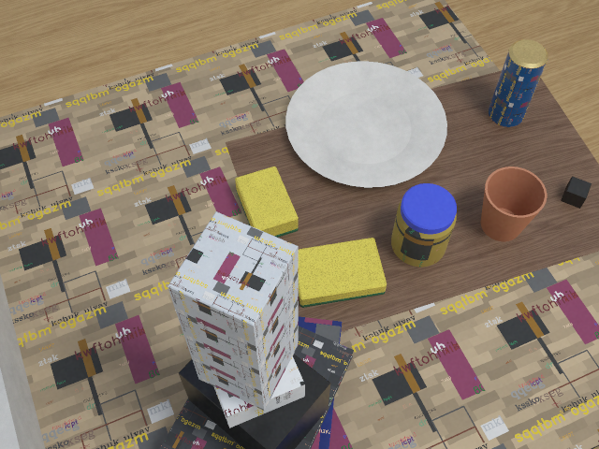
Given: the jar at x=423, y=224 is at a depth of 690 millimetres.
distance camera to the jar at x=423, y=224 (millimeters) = 690
